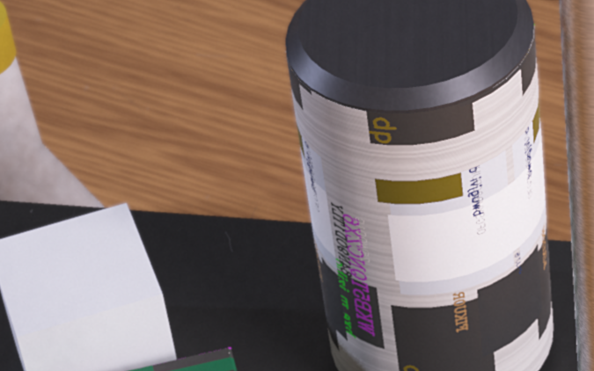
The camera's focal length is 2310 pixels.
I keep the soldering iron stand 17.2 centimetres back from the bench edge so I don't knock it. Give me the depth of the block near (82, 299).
Looks like 65.9 centimetres.
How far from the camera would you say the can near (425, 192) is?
Roughly 60.5 centimetres from the viewpoint.
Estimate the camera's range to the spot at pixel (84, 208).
Somewhere near 75.5 centimetres.
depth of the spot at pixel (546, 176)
The depth is 117.1 centimetres.
